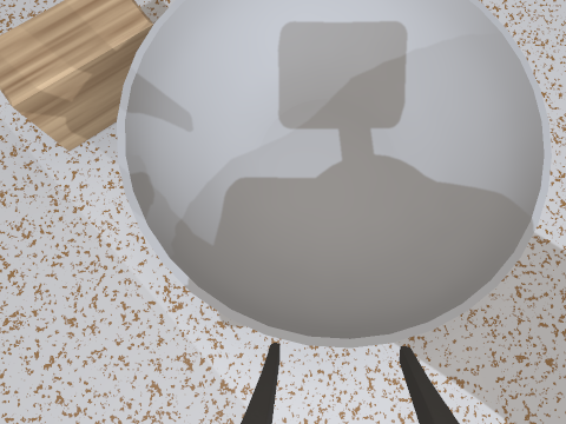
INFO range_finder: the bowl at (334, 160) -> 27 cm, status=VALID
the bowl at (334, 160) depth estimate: 27 cm.
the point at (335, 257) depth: 25.3 cm.
